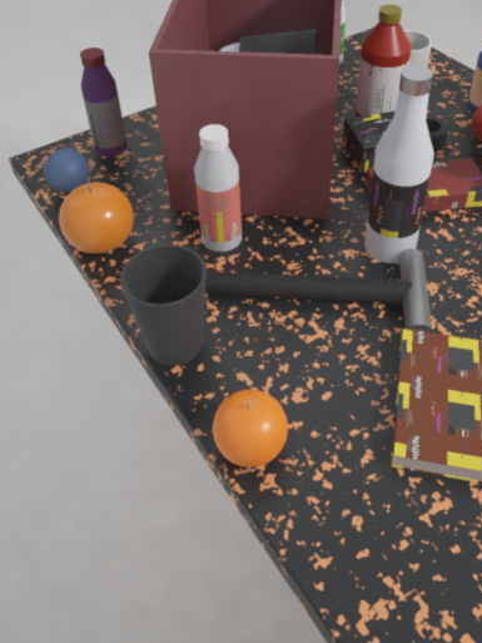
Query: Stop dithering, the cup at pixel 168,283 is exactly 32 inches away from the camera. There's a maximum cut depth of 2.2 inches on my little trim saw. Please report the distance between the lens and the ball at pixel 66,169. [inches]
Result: 38.8 inches
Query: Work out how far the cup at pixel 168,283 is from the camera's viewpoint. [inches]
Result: 32 inches
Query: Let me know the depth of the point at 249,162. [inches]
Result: 35.9 inches
